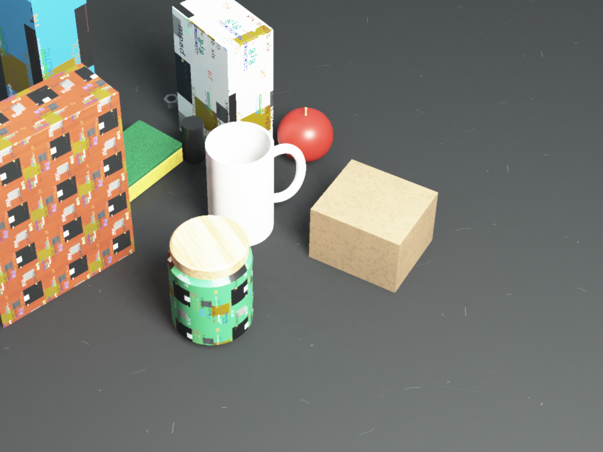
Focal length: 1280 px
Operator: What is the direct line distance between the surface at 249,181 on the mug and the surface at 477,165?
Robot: 11.6 inches.
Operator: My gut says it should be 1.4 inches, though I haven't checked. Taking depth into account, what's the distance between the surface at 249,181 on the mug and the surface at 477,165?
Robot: 11.6 inches.
